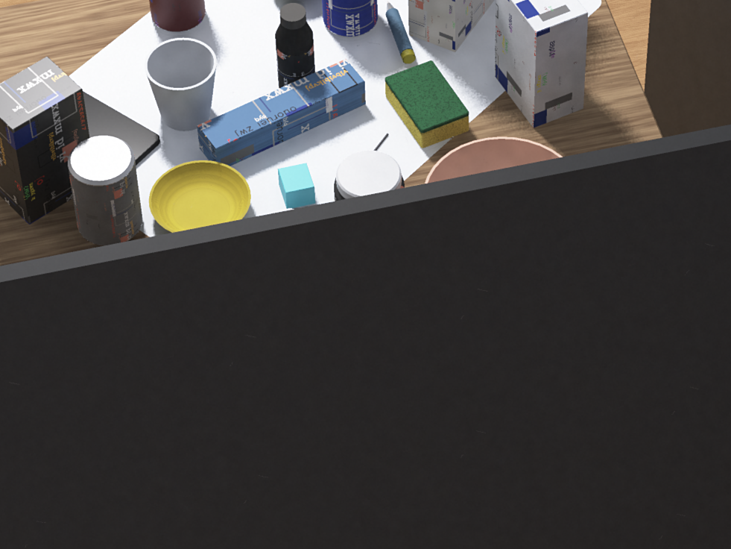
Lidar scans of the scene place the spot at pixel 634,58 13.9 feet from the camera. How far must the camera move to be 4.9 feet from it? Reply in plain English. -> That would be 9 feet.
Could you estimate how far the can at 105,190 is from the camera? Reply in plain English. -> Depth: 9.5 feet.
